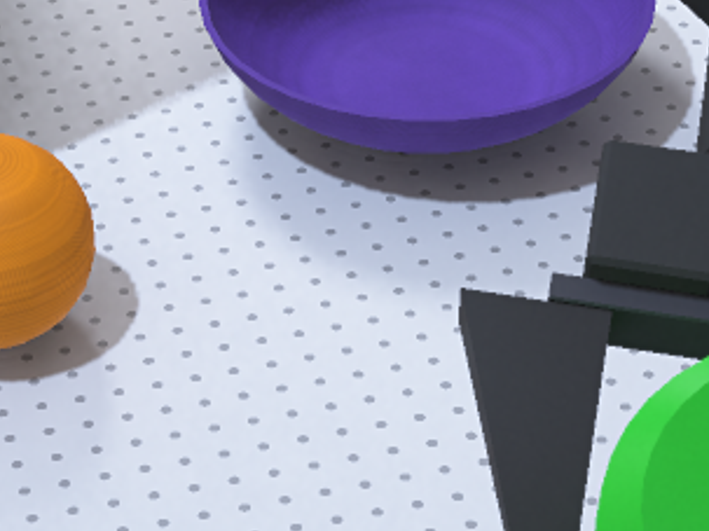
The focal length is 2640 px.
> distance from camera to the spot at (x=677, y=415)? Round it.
About 16 in
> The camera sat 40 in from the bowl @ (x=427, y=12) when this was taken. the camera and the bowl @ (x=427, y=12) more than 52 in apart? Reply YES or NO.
NO
